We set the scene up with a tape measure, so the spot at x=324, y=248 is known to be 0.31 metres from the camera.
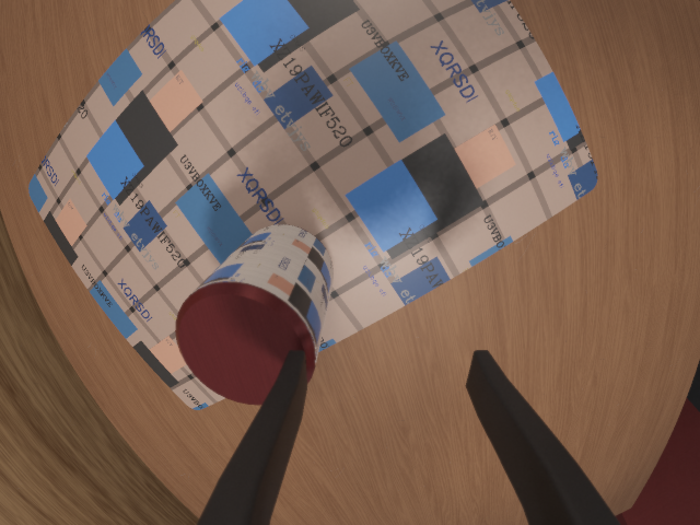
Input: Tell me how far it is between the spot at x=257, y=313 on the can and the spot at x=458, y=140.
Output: Straight line: 0.22 metres.
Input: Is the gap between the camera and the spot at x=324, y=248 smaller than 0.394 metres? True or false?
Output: true
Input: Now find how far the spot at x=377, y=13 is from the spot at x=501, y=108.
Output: 0.137 metres
